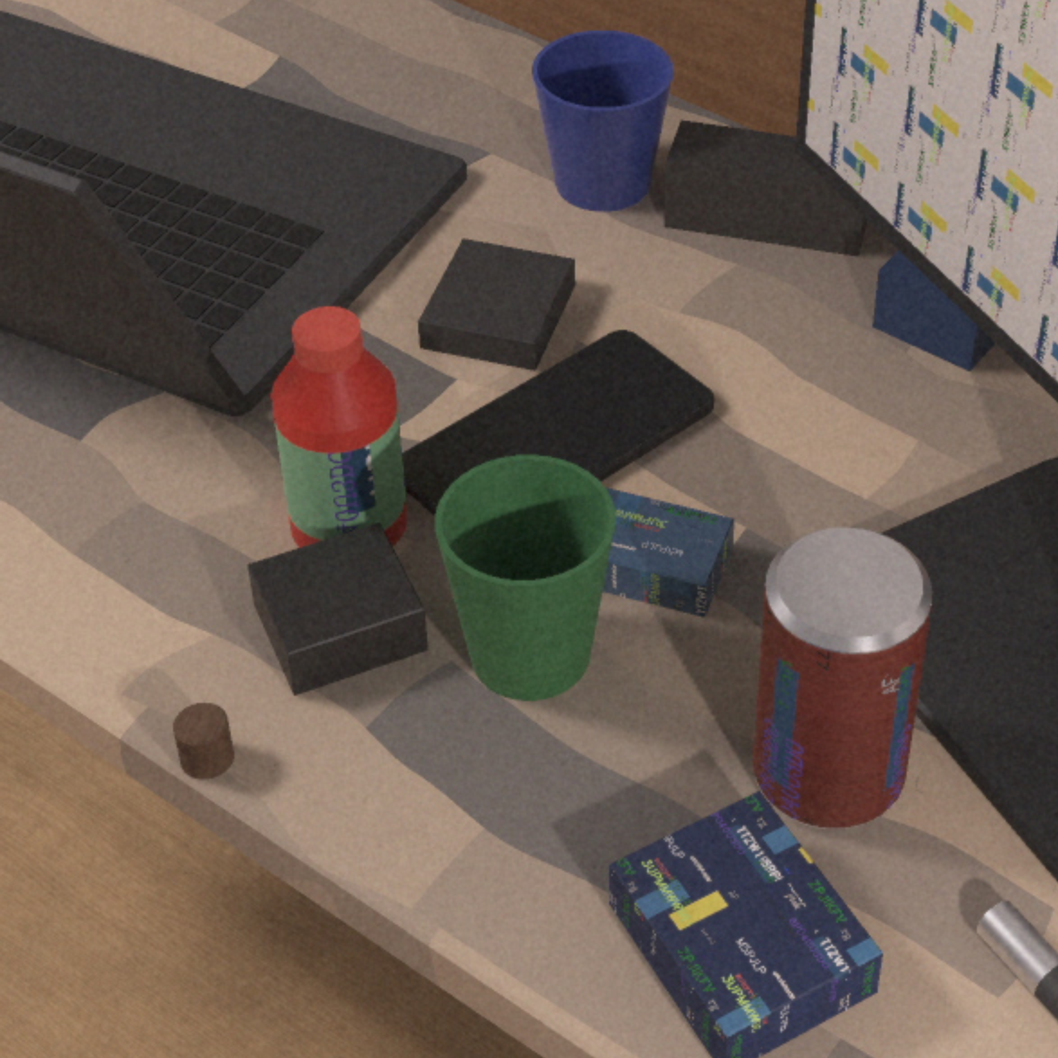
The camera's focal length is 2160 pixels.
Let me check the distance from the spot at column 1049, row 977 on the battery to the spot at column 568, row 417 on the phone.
It's about 37.8 centimeters.
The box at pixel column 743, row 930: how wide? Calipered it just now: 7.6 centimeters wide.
That's given as 7.6 centimeters.
